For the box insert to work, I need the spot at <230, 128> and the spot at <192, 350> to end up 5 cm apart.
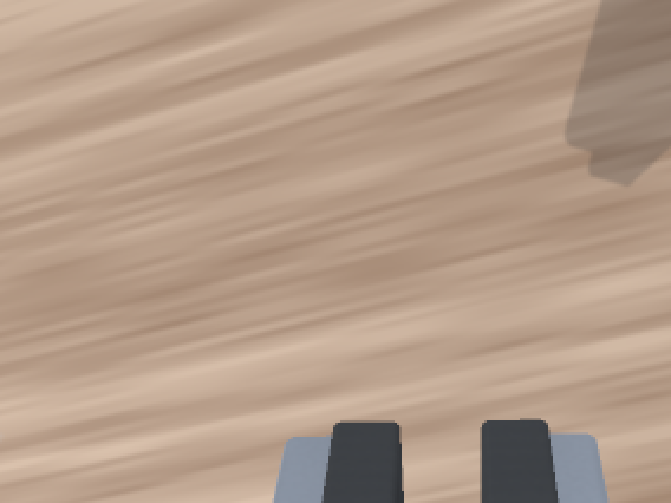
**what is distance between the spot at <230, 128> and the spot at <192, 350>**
3.7 cm

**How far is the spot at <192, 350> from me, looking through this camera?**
16.2 cm

